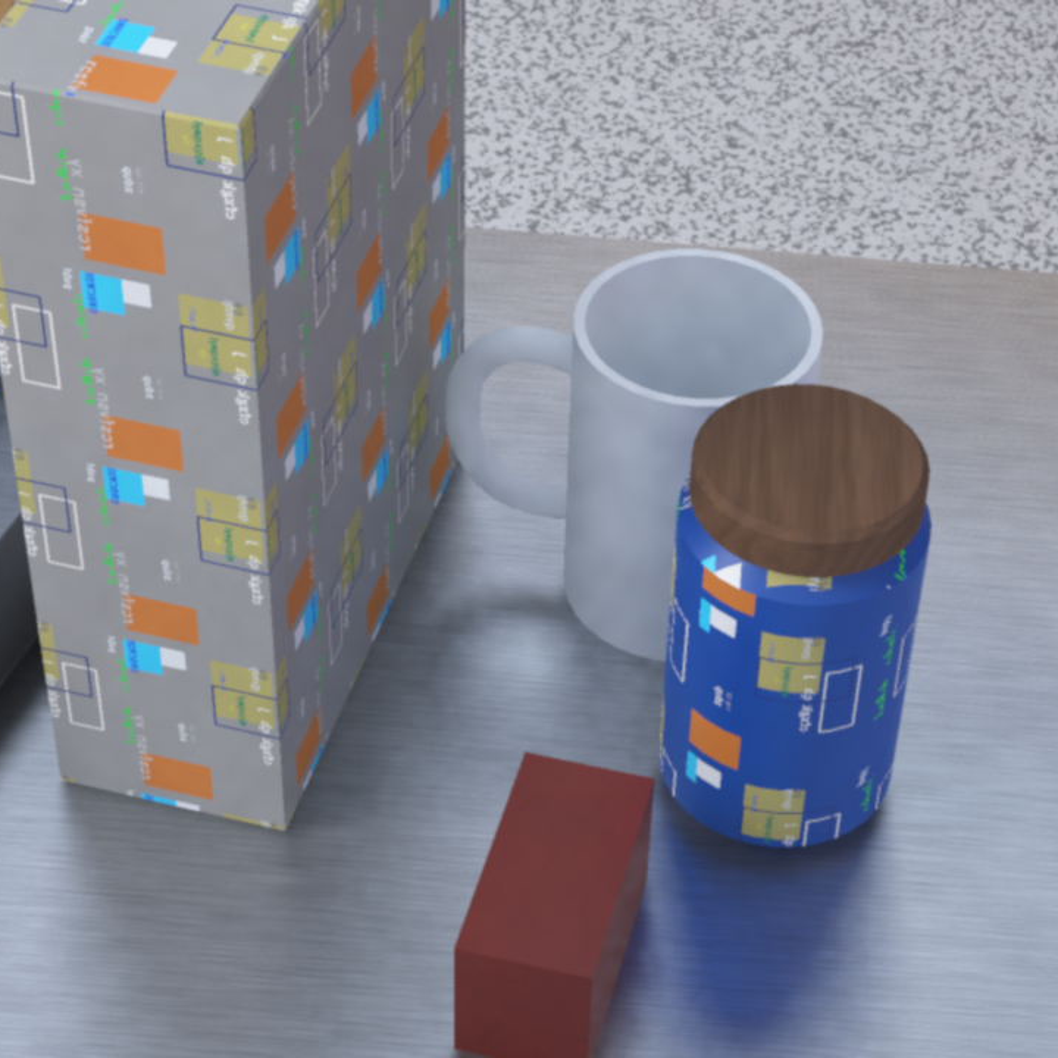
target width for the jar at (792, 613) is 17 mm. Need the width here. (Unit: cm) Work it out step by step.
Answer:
Distance from the camera ≈ 69.0 cm
Endpoints: (670, 600), (915, 630)
Span in pixels = √((915 - 670)² + (630 - 600)²) = 247 px
Focal length ≈ 2740 px
Real span = distance from the camera · span in pixels / focal length = 69.0 · 247 / 2740 = 6.2 cm
